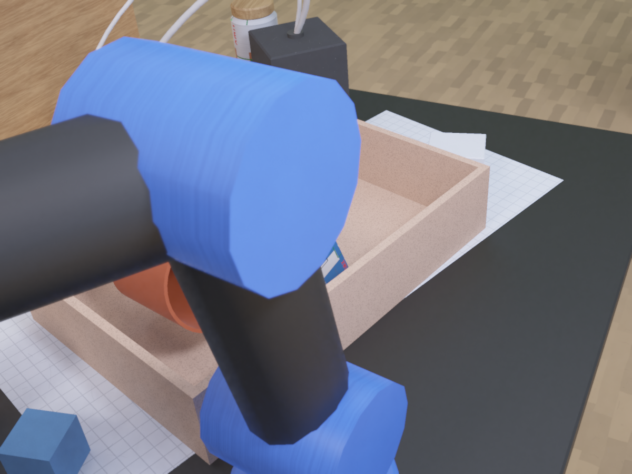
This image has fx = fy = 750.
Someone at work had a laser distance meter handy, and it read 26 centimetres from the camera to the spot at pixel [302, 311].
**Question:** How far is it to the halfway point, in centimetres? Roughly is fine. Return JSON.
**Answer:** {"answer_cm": 13}

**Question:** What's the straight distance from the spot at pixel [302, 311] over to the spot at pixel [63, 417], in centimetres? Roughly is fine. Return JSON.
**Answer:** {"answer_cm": 21}

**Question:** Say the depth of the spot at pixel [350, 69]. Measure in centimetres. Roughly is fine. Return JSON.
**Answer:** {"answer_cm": 187}

